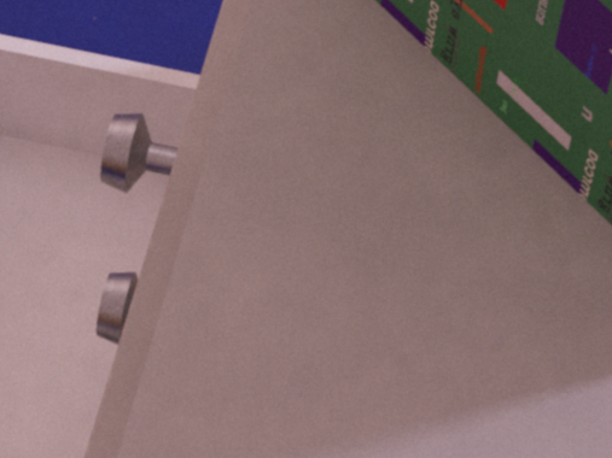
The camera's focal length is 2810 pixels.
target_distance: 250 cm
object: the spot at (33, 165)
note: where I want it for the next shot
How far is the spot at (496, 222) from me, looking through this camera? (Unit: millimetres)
~883 mm.
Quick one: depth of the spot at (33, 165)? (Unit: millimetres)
~1225 mm.
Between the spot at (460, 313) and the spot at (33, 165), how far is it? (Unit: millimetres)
~405 mm.
